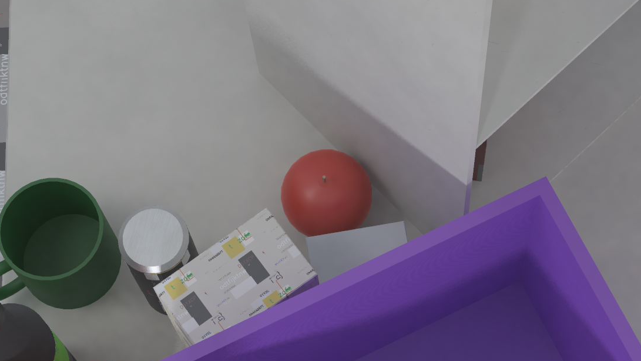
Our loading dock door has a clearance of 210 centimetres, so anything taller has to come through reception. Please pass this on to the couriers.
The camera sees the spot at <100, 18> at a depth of 145 centimetres.
